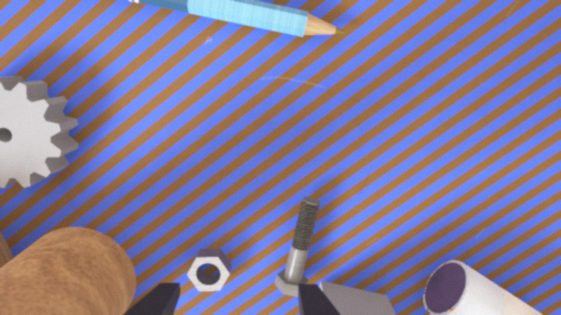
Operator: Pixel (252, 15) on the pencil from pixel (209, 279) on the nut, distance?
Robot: 4 inches
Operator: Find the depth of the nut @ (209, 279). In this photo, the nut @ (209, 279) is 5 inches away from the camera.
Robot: 5 inches
